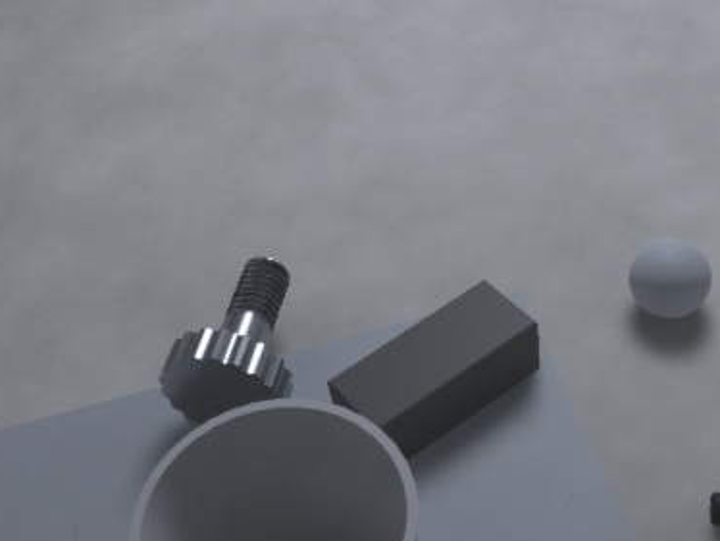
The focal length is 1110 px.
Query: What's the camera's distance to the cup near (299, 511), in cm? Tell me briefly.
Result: Approximately 34.1 cm.
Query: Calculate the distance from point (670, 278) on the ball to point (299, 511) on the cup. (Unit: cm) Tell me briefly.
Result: Roughly 16.6 cm.
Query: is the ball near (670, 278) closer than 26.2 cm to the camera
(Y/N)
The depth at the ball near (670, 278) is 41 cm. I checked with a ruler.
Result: N
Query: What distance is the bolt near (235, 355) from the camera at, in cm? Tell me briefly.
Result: 38.6 cm from the camera.
